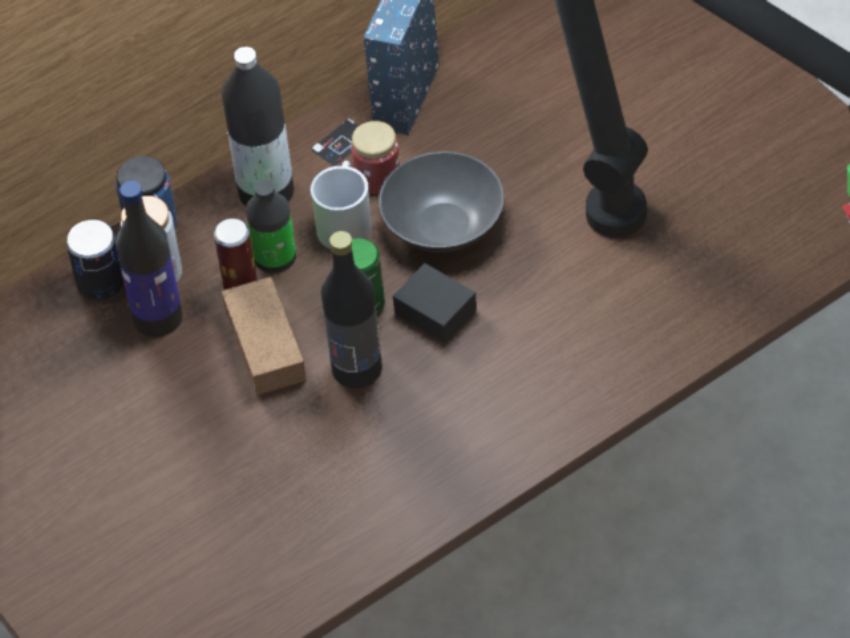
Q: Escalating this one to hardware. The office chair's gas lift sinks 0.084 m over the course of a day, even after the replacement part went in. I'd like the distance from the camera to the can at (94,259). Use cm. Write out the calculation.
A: Real size: about 6.8 cm
Edge pixels: (73, 264), (117, 256)
Apparent size = sqrt((117 - 73)^2 + (264 - 256)^2) = 45 px
Focal length: about 2940 px
Depth = focal length * real size / apparent size = 2940 * 6.8 / 45 = 444.3 cm
